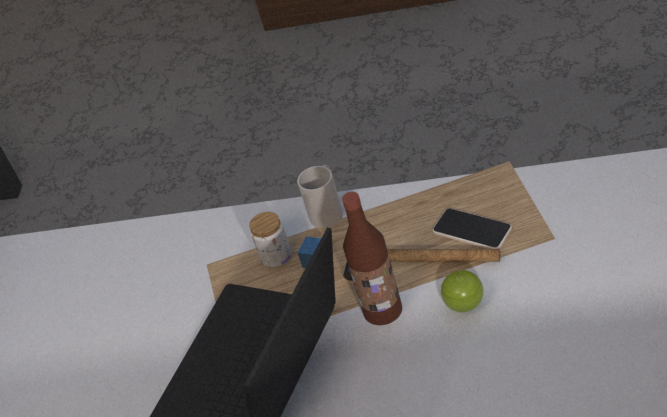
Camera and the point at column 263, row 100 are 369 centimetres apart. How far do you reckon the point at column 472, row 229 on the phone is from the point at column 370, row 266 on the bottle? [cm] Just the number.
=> 31
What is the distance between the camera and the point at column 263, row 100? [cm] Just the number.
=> 369
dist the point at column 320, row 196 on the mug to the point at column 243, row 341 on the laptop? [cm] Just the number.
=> 33
